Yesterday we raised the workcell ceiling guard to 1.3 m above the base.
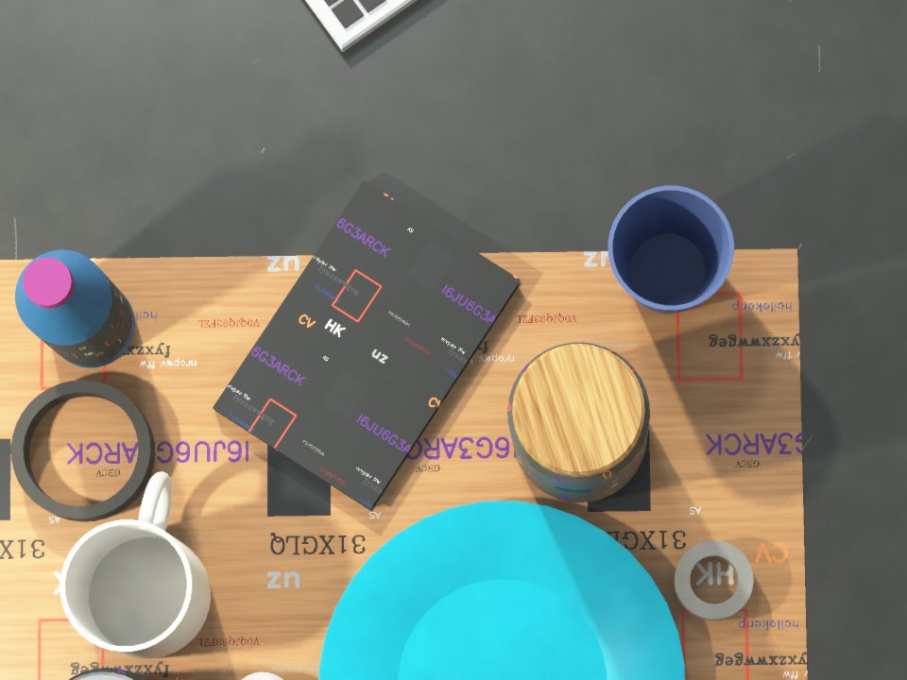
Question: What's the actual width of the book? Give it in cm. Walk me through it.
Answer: Depth ≈ 223.0 cm
Edge pixels: (288, 293), (445, 396)
Span in the image = √((445 − 288)² + (396 − 293)²) = 188 px
Focal length ≈ 3350 px
Actual span = depth × span in the image / focal length = 223.0 × 188 / 3350 = 12.5 cm
